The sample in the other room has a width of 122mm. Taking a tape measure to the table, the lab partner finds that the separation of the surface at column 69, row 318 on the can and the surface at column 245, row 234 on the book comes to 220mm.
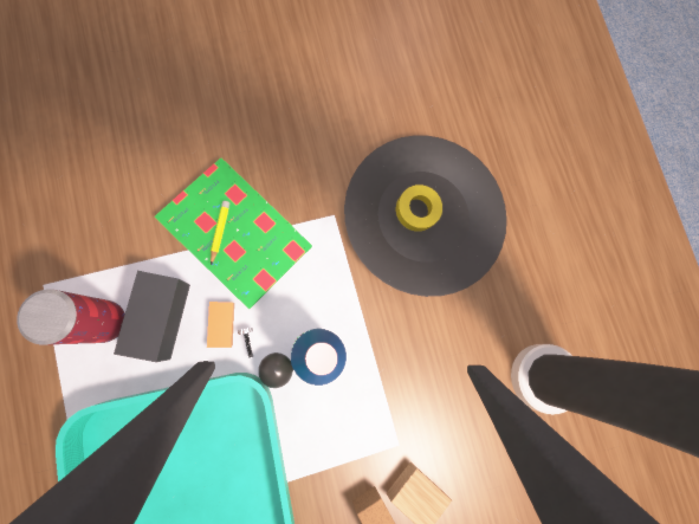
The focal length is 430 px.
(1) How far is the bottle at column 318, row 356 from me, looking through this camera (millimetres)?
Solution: ~405mm.
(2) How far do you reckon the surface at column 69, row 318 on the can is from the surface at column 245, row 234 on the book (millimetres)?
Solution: 220mm.
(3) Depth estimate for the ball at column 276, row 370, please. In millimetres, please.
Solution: ~500mm.
